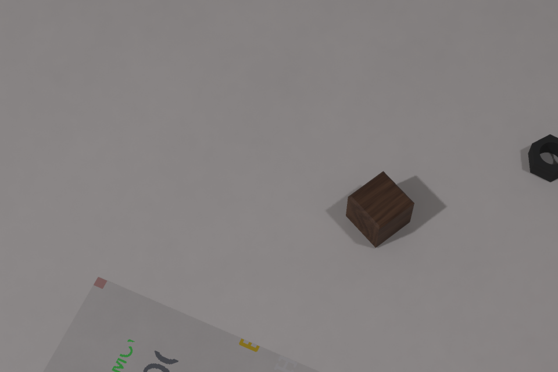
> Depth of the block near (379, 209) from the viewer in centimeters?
50.4 centimeters
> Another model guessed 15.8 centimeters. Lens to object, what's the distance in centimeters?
50.4 centimeters
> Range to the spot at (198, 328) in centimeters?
49.9 centimeters
